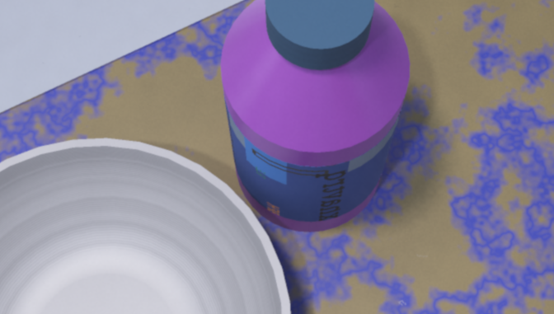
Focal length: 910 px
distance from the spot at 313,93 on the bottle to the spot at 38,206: 5.3 inches.
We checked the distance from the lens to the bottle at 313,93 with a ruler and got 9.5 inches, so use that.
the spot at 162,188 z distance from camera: 12.4 inches.
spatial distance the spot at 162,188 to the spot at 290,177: 2.3 inches.
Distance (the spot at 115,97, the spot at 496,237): 6 inches.
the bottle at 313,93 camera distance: 9.5 inches.
